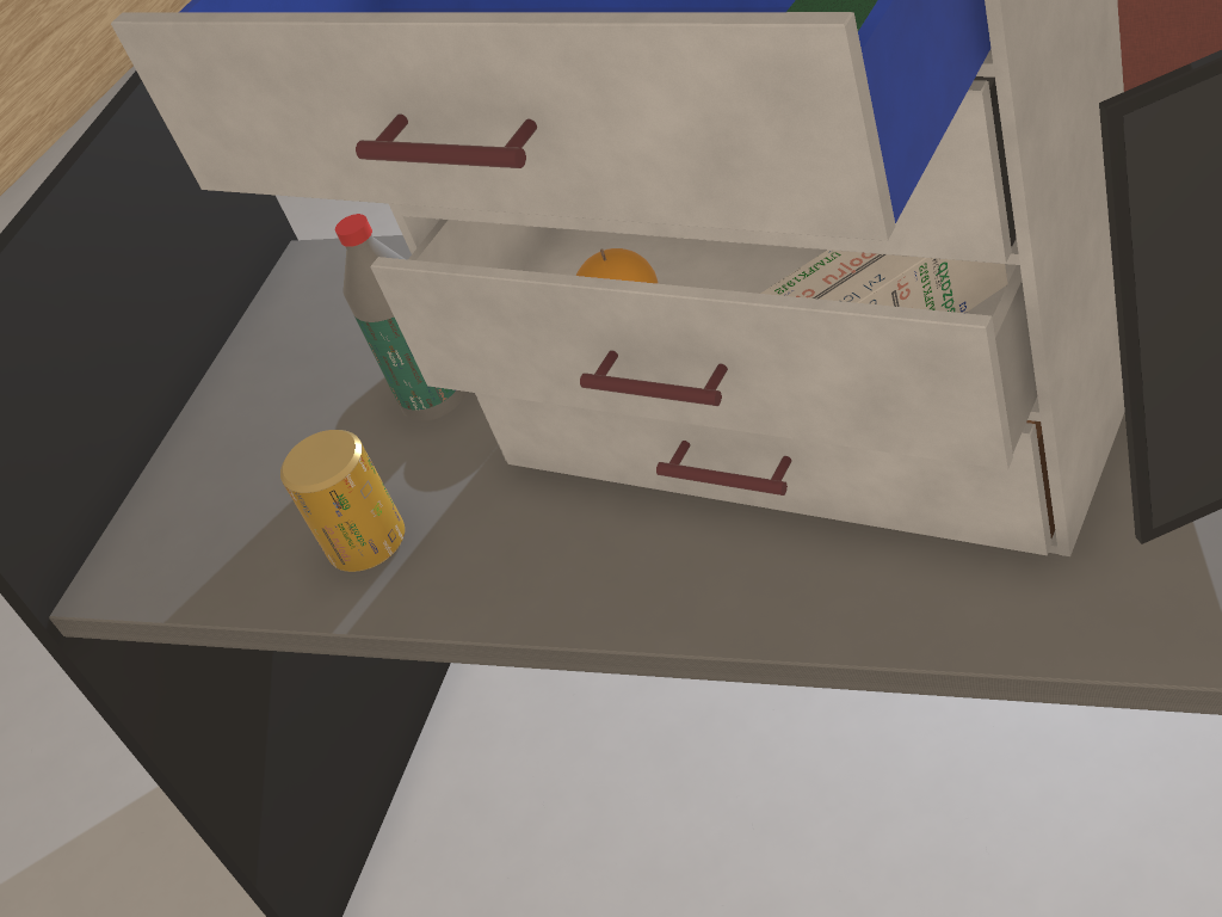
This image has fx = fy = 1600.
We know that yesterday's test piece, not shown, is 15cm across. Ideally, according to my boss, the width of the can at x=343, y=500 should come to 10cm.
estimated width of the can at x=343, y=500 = 7cm
